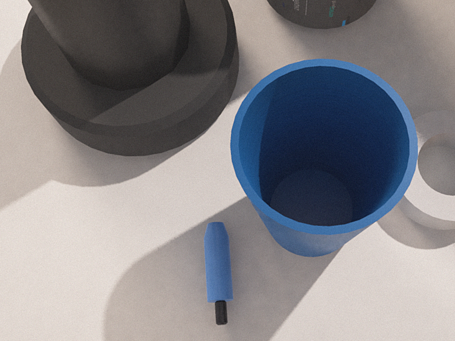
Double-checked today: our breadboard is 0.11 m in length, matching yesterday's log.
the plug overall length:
0.05 m
